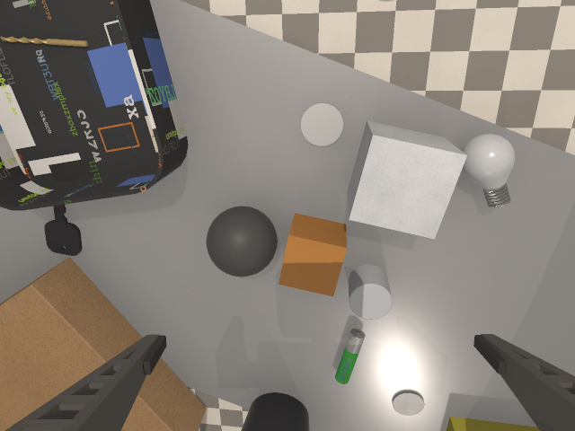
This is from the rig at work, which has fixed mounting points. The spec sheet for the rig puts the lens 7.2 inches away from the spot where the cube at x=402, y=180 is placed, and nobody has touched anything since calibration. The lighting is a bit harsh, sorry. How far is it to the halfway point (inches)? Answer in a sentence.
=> Going by the figure you gave, it's 3.6 inches.
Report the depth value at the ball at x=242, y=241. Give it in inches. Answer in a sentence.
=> The z-distance from the camera to the ball at x=242, y=241 is 8.3 inches.
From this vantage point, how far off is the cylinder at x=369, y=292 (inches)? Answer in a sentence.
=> The depth of the cylinder at x=369, y=292 is 9.1 inches.
